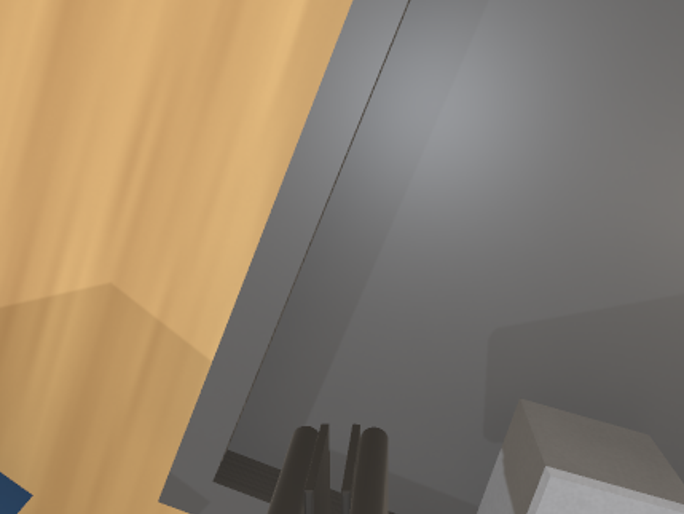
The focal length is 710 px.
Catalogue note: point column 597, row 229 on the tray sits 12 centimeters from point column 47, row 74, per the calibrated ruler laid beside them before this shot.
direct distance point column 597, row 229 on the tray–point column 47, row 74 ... 12 centimeters.
